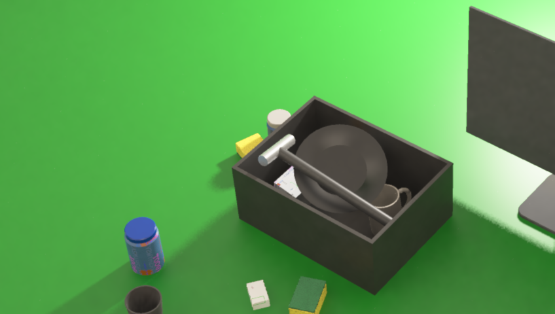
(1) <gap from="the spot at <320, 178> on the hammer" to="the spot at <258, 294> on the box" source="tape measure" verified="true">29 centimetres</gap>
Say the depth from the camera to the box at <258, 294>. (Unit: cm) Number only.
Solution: 289
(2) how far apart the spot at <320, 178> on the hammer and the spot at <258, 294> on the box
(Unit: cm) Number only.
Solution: 29
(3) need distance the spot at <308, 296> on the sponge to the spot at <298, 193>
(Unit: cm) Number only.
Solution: 27
